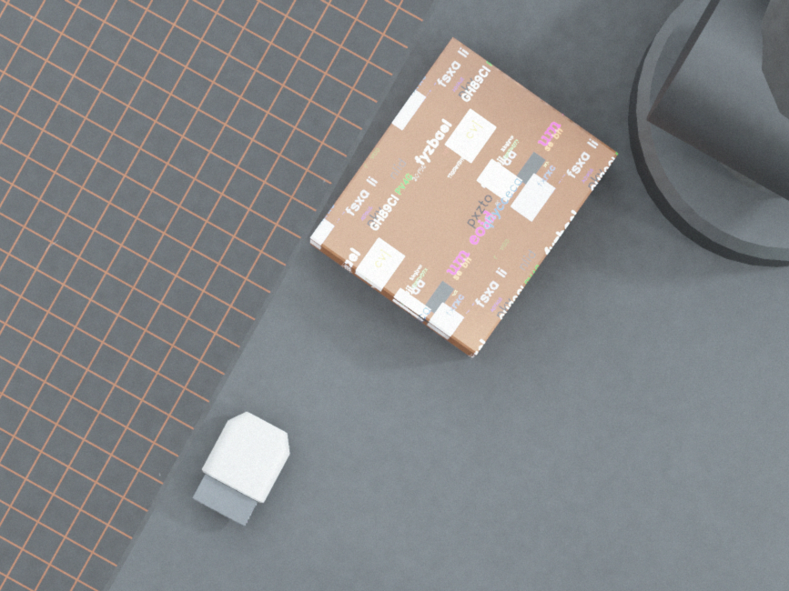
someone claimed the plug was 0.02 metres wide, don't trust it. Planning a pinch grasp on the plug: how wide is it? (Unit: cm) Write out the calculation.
Distance ≈ 101.3 cm
Opposite edges: (211, 450), (273, 484)
Span in the image = √((273 − 211)² + (484 − 450)²) = 71 px
Focal length ≈ 2830 px
Physical span = distance × span in the image ÷ focal length = 101.3 × 71 ÷ 2830 = 2.5 cm
